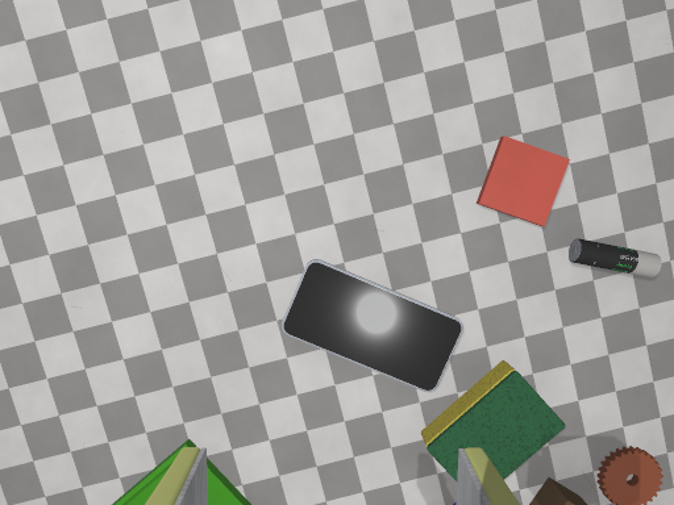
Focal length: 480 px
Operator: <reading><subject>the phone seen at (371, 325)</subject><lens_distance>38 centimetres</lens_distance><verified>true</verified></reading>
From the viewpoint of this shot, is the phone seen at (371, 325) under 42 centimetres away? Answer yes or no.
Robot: yes
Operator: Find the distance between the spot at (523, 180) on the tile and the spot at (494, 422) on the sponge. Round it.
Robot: 19 centimetres
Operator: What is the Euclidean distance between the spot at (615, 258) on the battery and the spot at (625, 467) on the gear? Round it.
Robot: 18 centimetres
